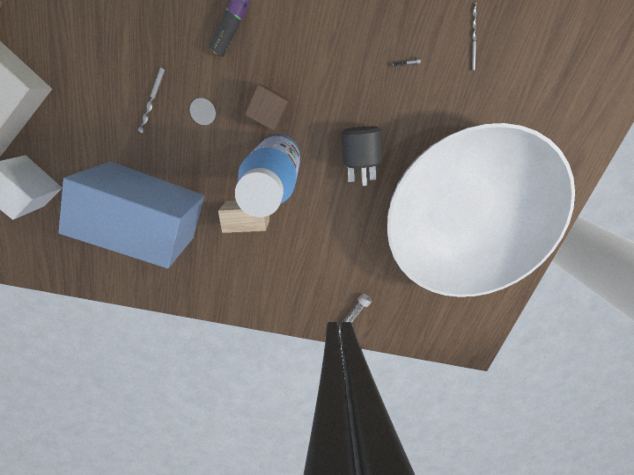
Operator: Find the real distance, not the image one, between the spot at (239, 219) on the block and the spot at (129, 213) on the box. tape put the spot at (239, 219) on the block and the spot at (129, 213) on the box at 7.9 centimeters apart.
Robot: 7.9 centimeters
